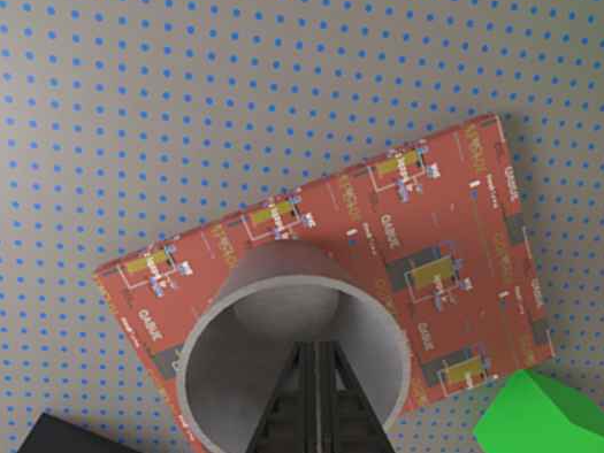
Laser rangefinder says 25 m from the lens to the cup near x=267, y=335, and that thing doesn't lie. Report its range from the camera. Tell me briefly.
That 25 m doesn't fit this picture. I'd estimate 25 centimetres.
